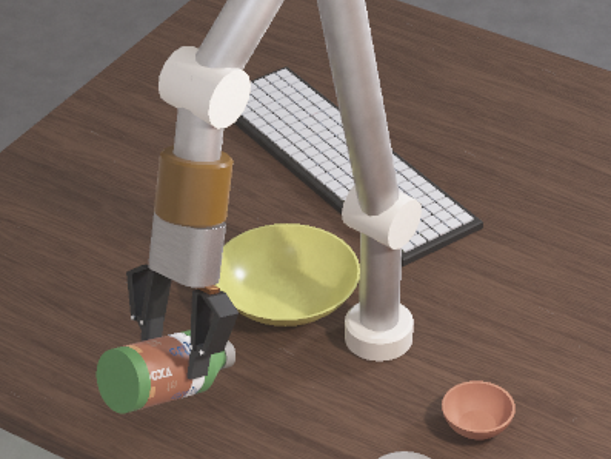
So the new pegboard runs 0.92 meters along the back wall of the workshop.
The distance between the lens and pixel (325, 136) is 2.68 meters.
